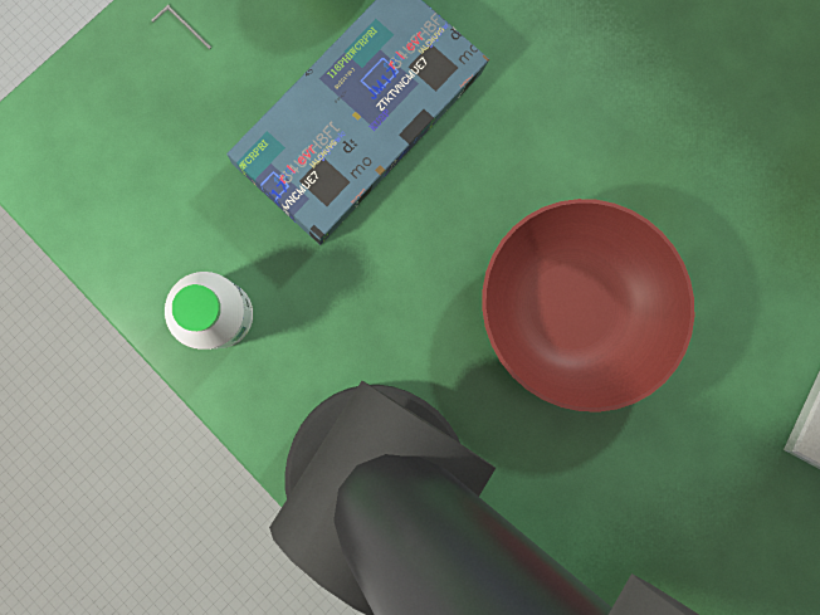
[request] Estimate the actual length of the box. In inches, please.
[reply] 7.6 in
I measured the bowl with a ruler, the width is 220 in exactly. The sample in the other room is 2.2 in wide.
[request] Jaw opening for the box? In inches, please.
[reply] 3.9 in
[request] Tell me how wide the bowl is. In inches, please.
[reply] I think there's been a mix-up: it looks like 6.1 in, not 220 in.
